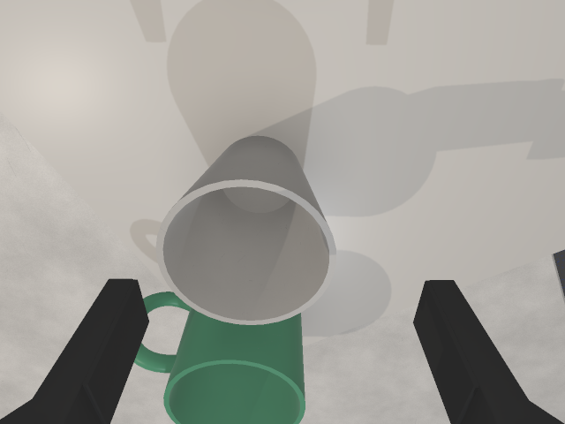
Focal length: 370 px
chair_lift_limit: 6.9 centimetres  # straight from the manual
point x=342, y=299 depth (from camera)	28 centimetres
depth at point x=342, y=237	26 centimetres
